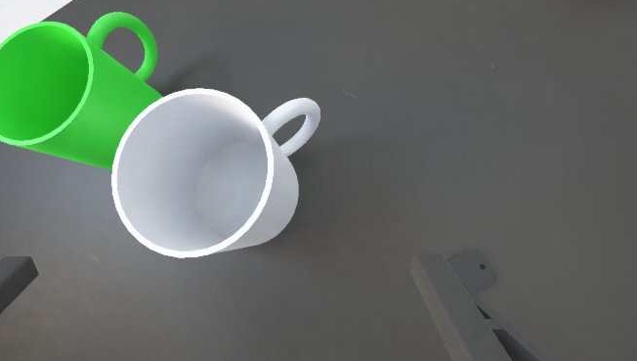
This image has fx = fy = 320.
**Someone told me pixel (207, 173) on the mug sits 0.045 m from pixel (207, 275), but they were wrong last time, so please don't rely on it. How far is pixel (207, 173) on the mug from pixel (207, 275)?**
They're about 0.084 m apart.

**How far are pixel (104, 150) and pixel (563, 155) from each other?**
About 0.342 m.

